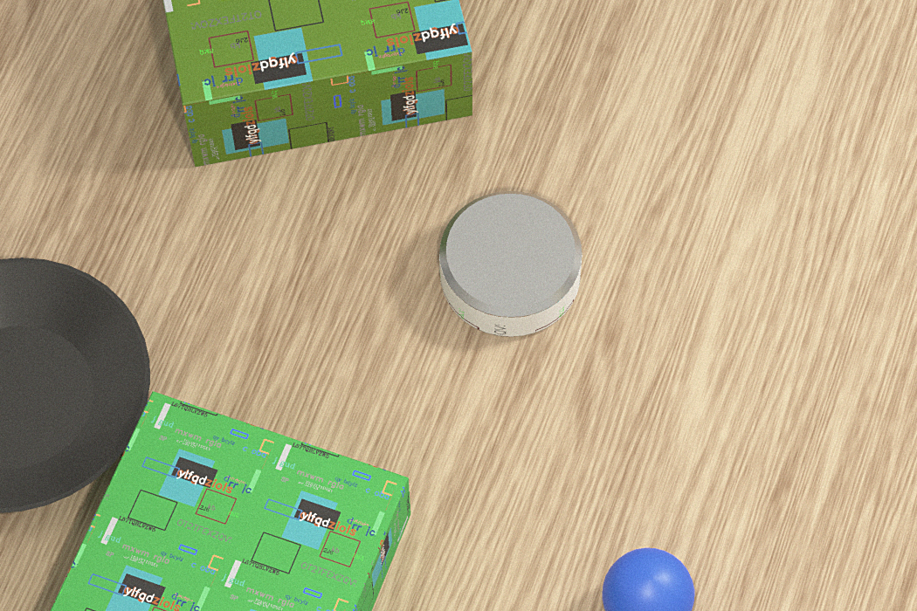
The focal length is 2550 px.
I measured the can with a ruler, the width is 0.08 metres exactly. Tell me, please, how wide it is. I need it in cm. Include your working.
True size: about 8.0 cm (from the question)
There's nothing to calculate: the width is 8.0 cm.
